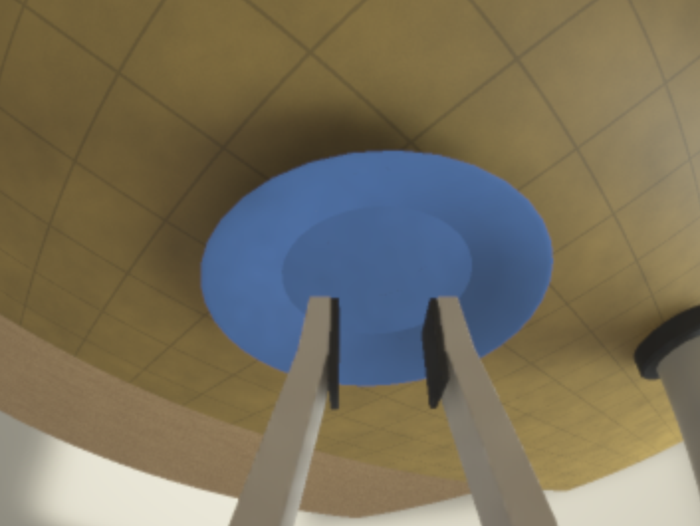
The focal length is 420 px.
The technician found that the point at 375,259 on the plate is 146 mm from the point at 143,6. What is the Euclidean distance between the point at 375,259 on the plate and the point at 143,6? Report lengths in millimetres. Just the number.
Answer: 146
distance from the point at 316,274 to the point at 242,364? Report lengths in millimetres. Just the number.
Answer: 113
